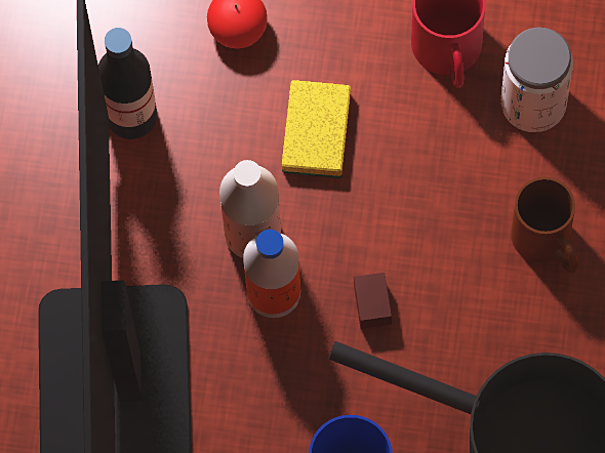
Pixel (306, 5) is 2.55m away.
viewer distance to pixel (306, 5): 2.55m
